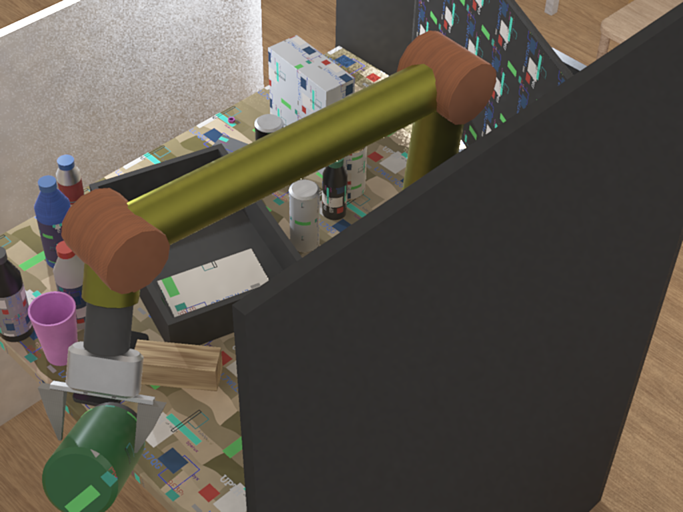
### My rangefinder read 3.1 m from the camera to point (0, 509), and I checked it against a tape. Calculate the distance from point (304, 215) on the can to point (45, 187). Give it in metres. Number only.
0.51

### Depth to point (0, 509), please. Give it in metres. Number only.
3.1

